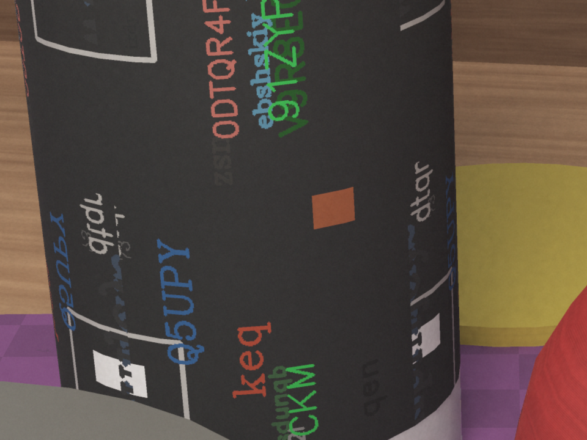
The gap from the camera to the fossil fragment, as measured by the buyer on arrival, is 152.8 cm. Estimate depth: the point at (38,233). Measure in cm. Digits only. 40.6
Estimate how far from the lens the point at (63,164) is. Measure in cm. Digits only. 26.7
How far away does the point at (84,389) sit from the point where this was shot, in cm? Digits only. 28.3
